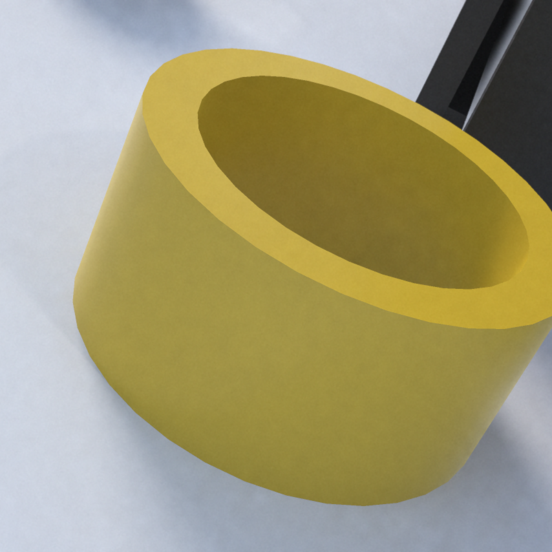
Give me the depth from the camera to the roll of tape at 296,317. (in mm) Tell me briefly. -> 214 mm from the camera.
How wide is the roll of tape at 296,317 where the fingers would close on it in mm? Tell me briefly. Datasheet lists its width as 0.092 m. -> It's 92 mm, as stated.
